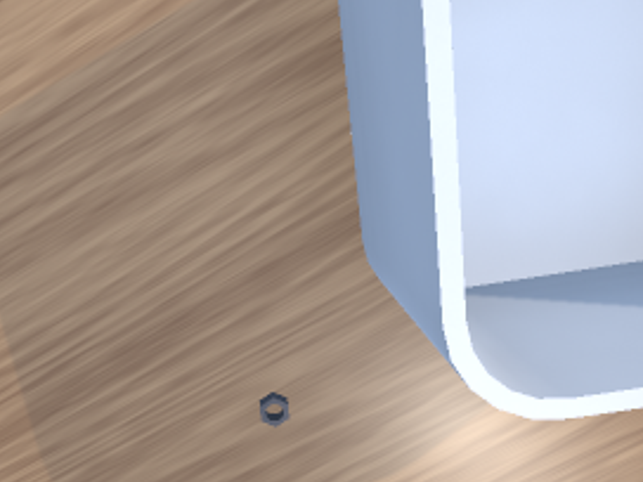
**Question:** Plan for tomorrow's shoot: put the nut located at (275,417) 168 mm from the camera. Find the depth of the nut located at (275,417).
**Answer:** Approximately 208 mm

